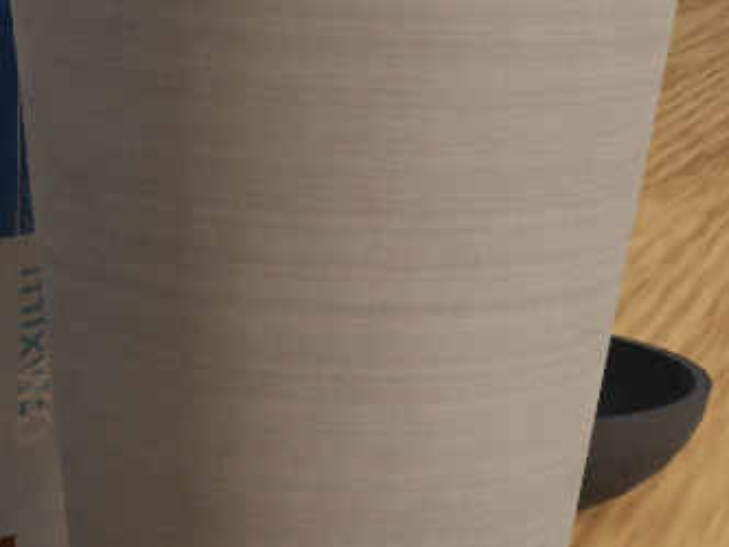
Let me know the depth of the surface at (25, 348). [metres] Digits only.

0.318

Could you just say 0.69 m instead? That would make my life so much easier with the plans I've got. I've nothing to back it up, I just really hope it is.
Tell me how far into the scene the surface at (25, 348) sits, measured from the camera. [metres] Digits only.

0.318

